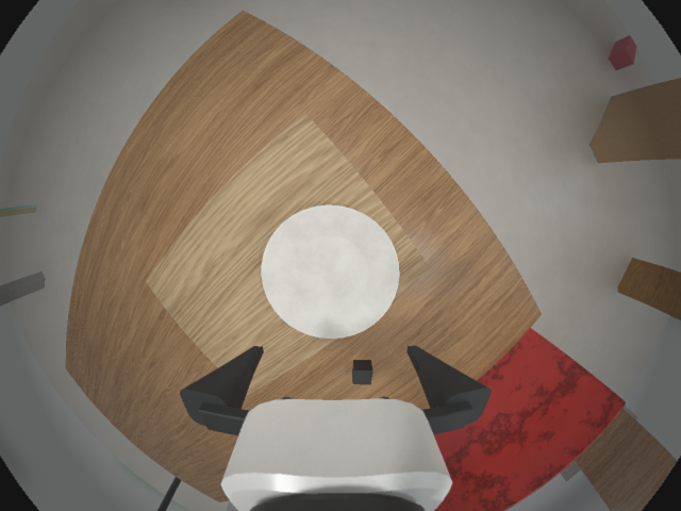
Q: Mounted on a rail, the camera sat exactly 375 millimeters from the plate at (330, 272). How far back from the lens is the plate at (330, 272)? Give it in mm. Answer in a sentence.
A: Along the camera's viewing axis, the plate at (330, 272) is 375 millimeters out.
